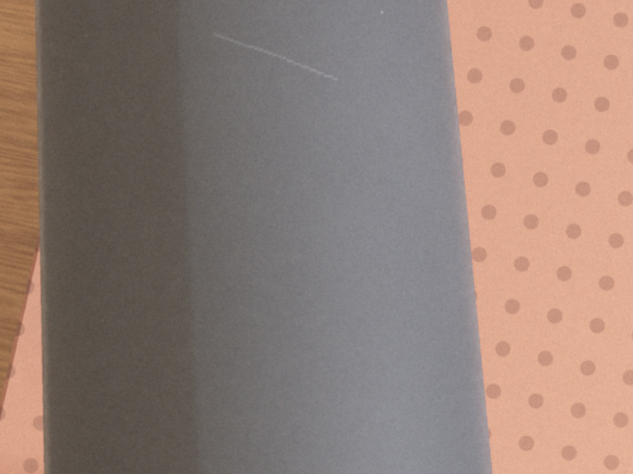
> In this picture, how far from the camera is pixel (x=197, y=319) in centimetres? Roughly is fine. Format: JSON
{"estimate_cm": 39}
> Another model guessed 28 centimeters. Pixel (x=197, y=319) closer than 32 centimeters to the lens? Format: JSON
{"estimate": false}
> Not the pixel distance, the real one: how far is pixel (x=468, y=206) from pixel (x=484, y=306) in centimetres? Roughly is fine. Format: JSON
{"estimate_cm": 5}
